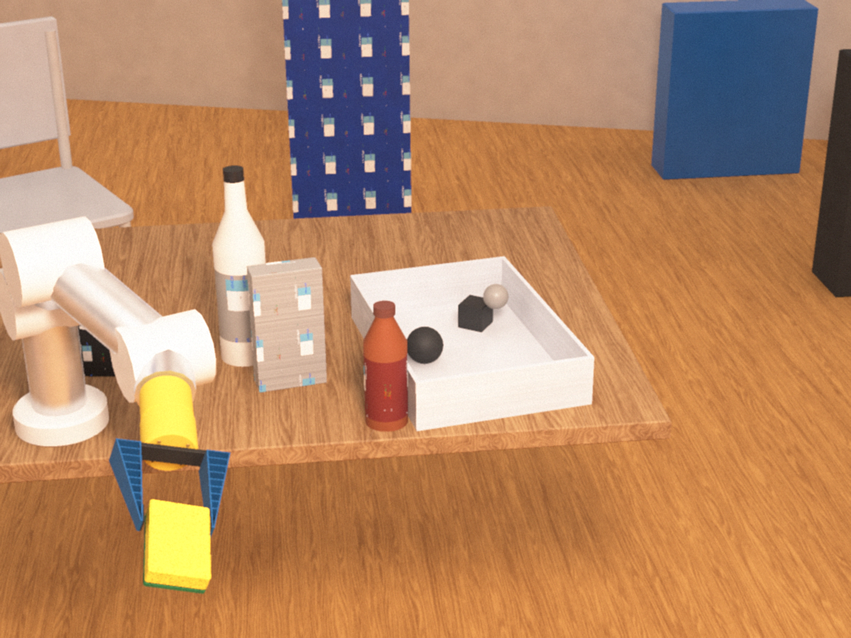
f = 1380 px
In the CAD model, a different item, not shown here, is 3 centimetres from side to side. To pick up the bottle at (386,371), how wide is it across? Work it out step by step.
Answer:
Depth ≈ 186.3 cm
Endpoints: (364, 366), (406, 365)
Span in the image = √((406 − 364)² + (366 − 365)²) = 42 px
Physical span = depth × span in the image / focal length = 186.3 × 42 / 1380 = 5.7 cm
